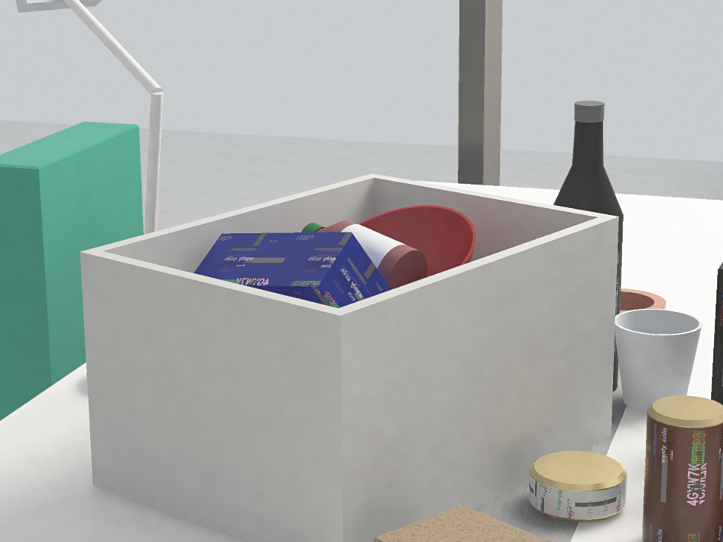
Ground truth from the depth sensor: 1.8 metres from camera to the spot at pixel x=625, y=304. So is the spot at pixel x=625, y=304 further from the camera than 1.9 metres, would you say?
no
